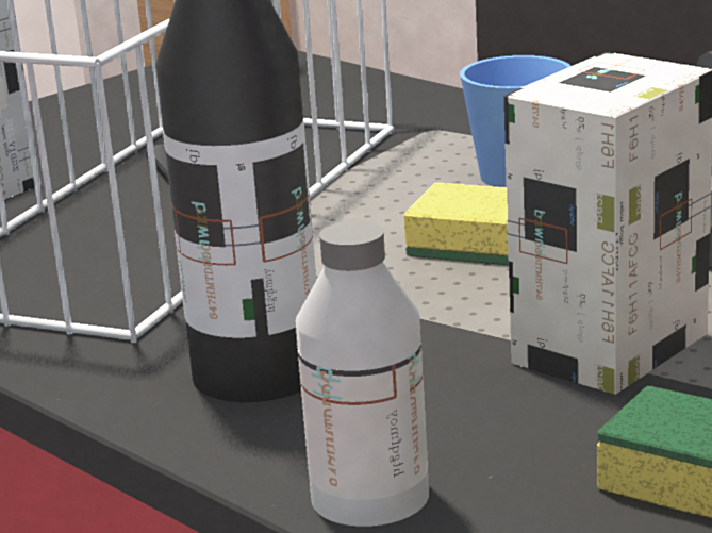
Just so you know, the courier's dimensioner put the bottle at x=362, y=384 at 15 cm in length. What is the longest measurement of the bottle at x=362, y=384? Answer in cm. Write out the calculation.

True size = 15.0 cm, as given
Answer: 15.0 cm
